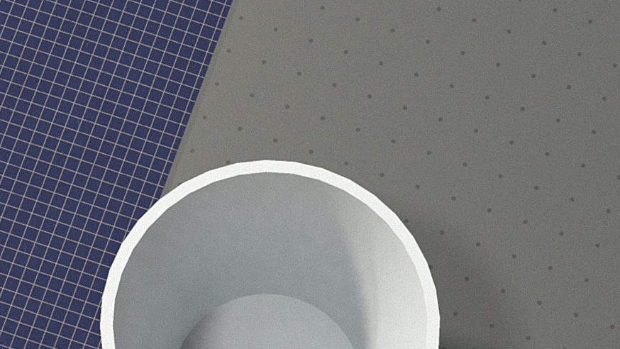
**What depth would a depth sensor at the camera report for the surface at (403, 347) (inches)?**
about 25 in

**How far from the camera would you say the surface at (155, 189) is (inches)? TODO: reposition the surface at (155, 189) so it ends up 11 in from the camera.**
about 60 in

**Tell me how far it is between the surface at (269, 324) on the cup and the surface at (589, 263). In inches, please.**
about 4 in

